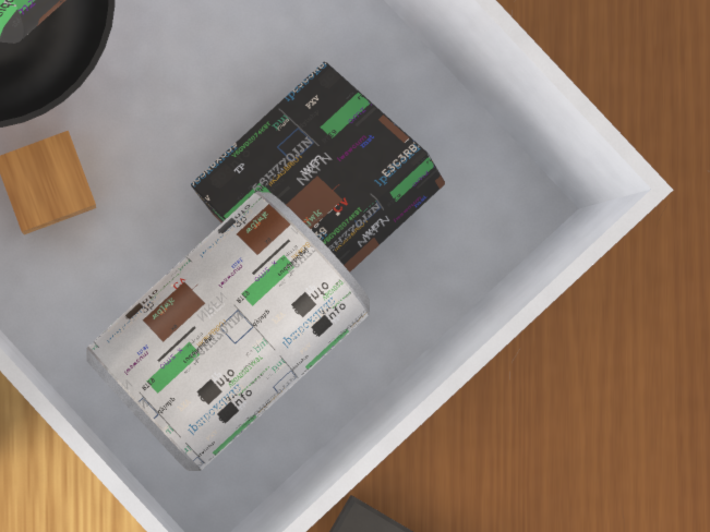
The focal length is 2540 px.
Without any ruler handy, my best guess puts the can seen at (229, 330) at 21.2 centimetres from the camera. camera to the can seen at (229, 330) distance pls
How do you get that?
Physical size: about 11.0 cm
Endpoints: (135, 416), (323, 243)
Size in pixels = sqrt((323 - 135)^2 + (416 - 243)^2) = 255 px
Distance from the camera = focal length * physical size / size in pixels = 2540 * 11.0 / 255 = 109.6 cm
